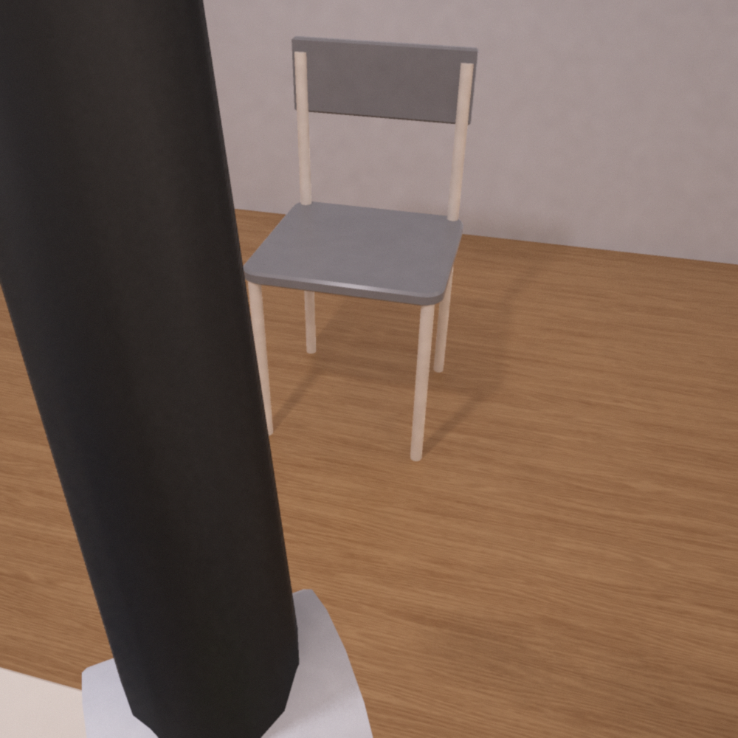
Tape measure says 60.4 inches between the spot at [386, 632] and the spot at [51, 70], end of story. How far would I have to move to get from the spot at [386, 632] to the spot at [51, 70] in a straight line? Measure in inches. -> 60.4
